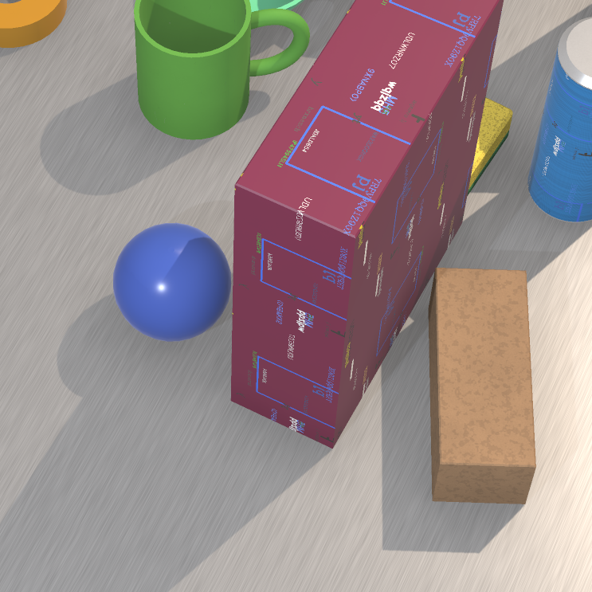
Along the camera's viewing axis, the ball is 112.6 cm out.
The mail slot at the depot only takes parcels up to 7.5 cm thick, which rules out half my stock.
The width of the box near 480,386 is 5.5 cm.
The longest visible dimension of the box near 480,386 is 13.1 cm.
